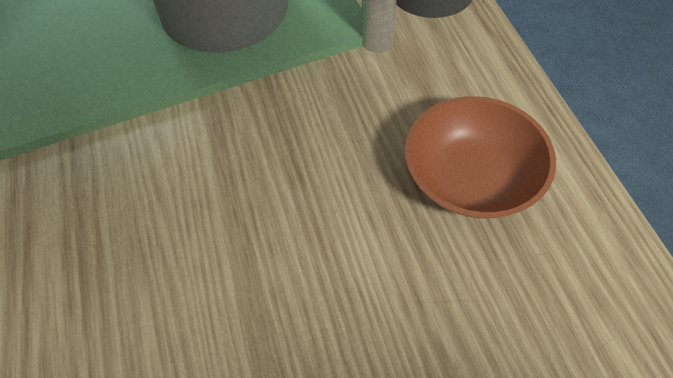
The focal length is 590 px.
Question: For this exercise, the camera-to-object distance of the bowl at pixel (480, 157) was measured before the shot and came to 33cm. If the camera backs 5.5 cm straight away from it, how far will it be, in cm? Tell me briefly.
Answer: It works out to 38.5 cm.

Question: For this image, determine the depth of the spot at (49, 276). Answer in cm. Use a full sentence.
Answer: The distance between the lens and the spot at (49, 276) is 30.3 cm.

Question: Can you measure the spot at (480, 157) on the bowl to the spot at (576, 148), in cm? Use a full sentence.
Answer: Between the spot at (480, 157) on the bowl and the spot at (576, 148), the distance is 5.7 cm.

